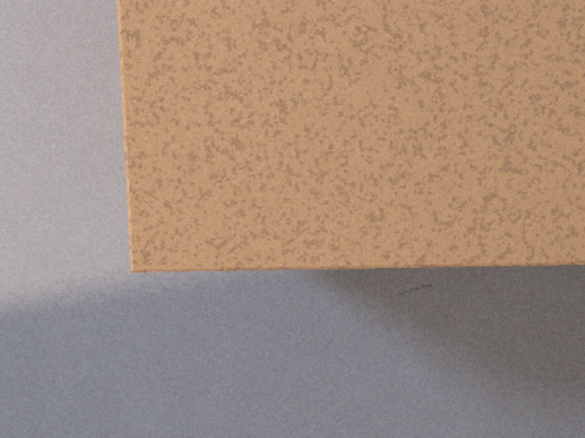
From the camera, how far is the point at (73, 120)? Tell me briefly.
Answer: 0.285 m.
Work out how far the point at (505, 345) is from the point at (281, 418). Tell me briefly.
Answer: roughly 0.079 m
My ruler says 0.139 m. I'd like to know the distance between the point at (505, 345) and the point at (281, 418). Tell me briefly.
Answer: Straight line: 0.139 m.
